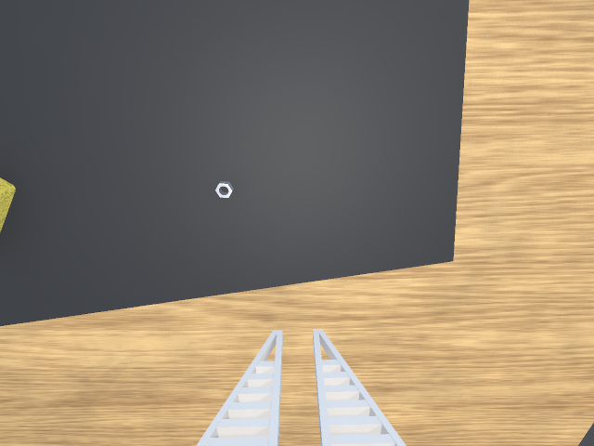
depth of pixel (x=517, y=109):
7 inches
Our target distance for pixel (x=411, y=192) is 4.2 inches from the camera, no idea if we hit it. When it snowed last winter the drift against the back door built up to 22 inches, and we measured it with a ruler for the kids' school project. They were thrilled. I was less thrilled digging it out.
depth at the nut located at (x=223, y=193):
7.7 inches
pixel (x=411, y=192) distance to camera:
7.8 inches
